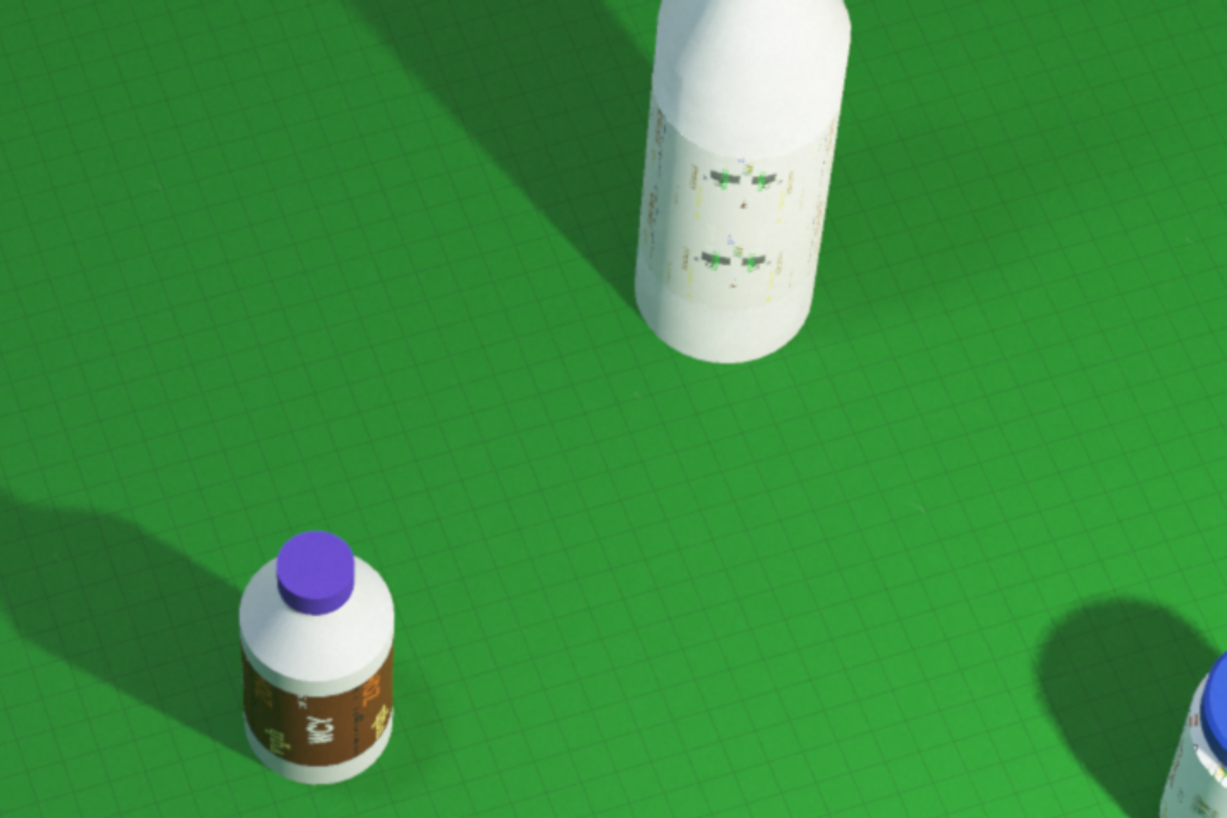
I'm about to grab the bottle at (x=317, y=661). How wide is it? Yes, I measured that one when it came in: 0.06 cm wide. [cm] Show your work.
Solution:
0.06 cm can't be right, so I'll go by the picture.
Distance from the camera ≈ 182.8 cm
Edge pixels: (242, 657), (392, 657)
Size in the image = 392 - 242 = 150 px
Focal length ≈ 4710 px
Physical size = distance from the camera · size in the image / focal length = 182.8 · 150 / 4710 = 5.8 cm
